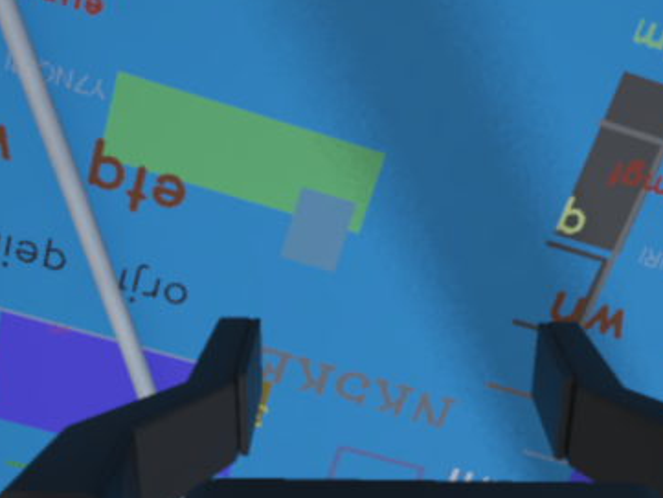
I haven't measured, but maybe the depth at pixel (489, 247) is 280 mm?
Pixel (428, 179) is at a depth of 238 mm.
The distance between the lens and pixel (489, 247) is 246 mm.
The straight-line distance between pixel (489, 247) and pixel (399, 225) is 30 mm.
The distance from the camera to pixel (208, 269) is 252 mm.
